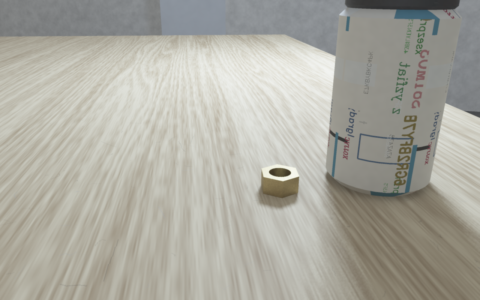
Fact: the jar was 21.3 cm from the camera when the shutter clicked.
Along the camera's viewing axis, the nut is 23.4 cm out.
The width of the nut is 2.2 cm.
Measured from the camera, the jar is 21.3 cm away.
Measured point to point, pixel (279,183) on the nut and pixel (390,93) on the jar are 7.8 cm apart.
